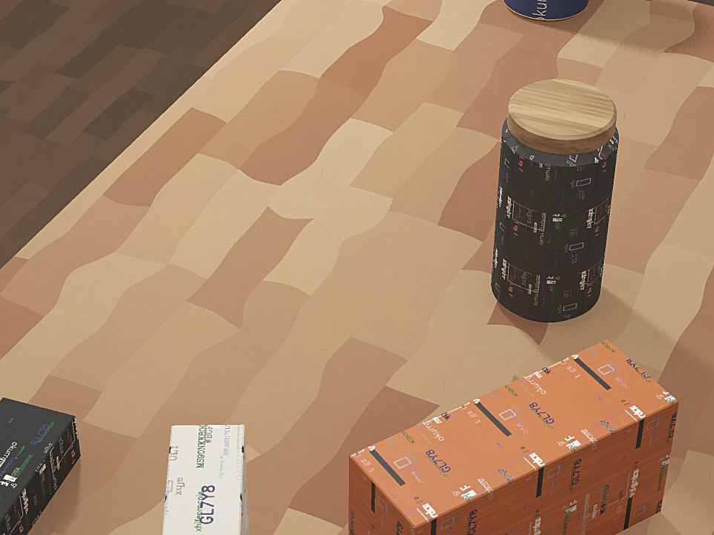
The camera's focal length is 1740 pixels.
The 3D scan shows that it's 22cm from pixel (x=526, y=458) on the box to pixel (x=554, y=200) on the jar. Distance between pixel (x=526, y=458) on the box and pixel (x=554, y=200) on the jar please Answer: 22cm.
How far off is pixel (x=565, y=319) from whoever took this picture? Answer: 117.8cm.
